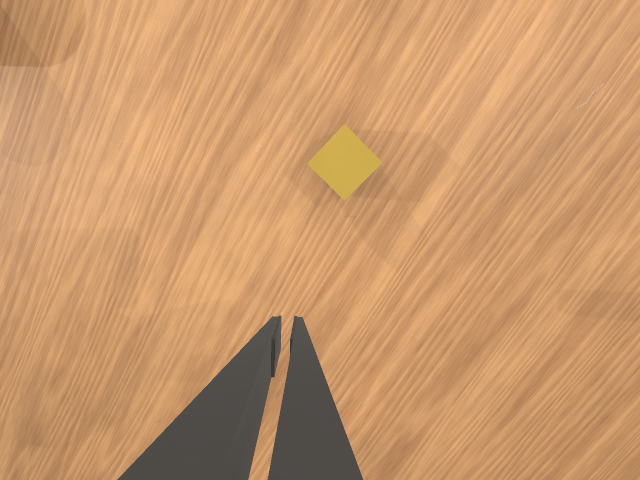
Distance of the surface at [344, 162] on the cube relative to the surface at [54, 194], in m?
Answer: About 0.193 m apart.
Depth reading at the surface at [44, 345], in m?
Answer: 0.256 m, roughly.
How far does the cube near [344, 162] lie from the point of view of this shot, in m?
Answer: 0.186 m.
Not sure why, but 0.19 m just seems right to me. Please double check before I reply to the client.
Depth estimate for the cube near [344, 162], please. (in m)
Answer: 0.186 m from the camera.
